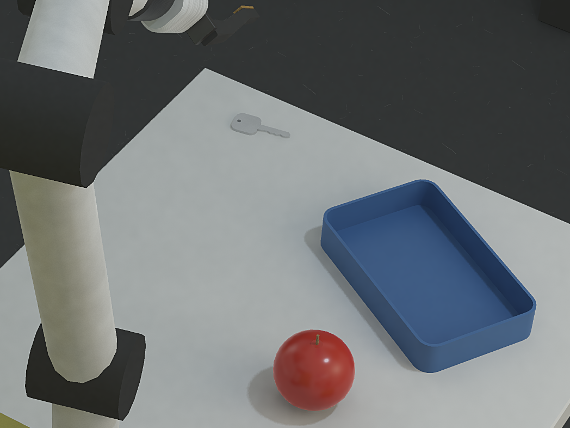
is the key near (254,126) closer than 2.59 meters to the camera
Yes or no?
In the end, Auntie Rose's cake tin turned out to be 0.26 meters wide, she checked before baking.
yes
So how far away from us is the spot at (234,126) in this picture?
2.11 meters
